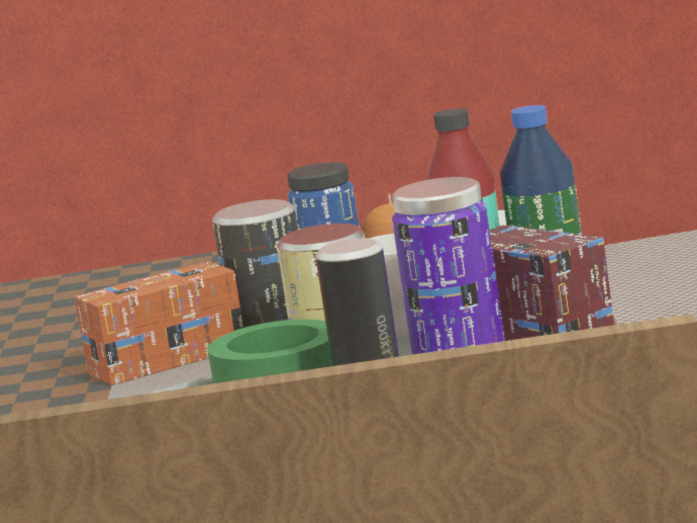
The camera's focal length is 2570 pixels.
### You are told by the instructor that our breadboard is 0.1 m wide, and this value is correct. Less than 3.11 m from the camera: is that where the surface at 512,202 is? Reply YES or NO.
YES.

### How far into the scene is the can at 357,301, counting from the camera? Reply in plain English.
It's 1.98 m away.

